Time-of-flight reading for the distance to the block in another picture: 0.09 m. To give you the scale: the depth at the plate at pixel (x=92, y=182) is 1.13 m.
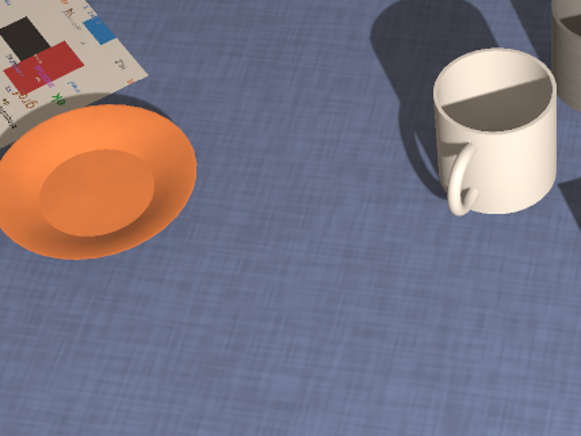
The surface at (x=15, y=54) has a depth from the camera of 1.22 m.
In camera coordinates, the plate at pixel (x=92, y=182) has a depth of 1.13 m.
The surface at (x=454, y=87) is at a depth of 1.08 m.
